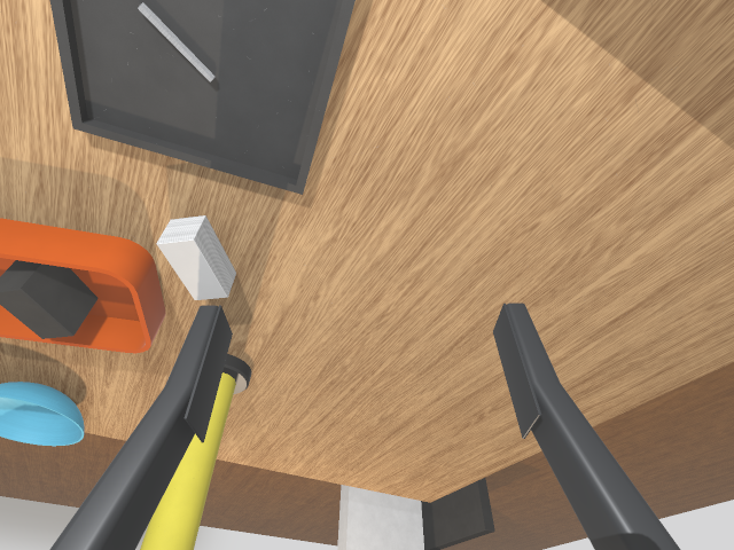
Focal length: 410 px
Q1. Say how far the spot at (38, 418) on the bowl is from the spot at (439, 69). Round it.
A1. 85 centimetres

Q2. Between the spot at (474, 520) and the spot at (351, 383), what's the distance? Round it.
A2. 227 centimetres

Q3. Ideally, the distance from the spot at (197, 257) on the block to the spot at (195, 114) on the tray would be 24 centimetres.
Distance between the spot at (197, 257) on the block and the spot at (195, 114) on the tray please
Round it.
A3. 13 centimetres

